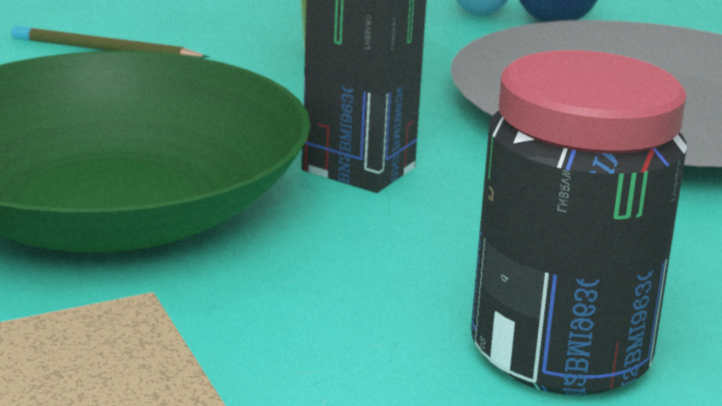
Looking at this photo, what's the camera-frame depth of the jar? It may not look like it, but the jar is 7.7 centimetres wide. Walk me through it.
Actual size ≈ 7.7 cm (as stated)
Edges: (482, 207), (672, 237)
Apparent size = sqrt((672 - 482)^2 + (237 - 207)^2) = 192 px
Focal length ≈ 1220 px
Depth = focal length * actual size / apparent size = 1220 * 7.7 / 192 = 48.9 cm
